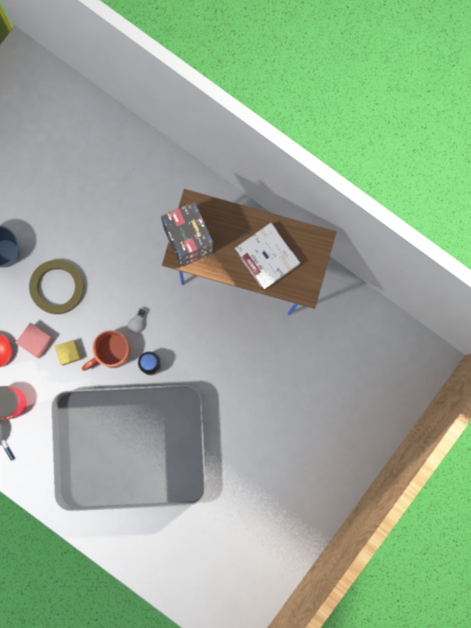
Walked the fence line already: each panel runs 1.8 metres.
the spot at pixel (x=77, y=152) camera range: 2.25 metres
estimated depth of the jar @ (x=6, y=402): 2.1 metres
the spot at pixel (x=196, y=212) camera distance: 1.81 metres
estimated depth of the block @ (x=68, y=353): 2.17 metres
